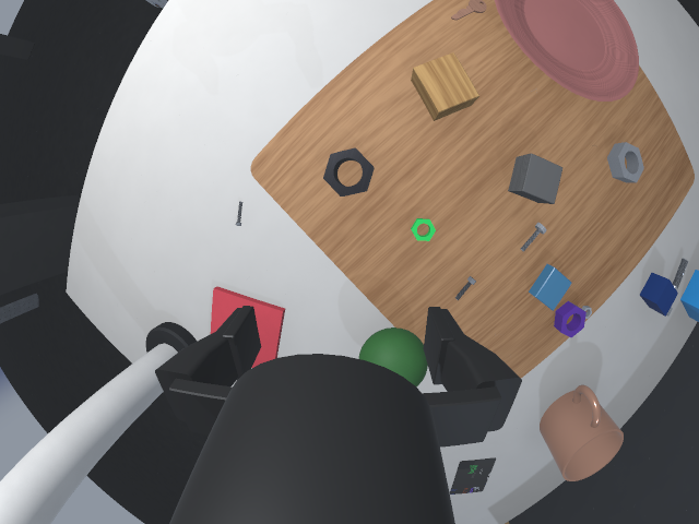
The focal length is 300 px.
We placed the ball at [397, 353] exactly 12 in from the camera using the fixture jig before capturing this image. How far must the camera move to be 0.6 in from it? 11.4 in
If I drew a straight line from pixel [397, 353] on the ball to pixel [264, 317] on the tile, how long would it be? Around 7.1 in
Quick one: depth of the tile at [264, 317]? Around 15.1 in
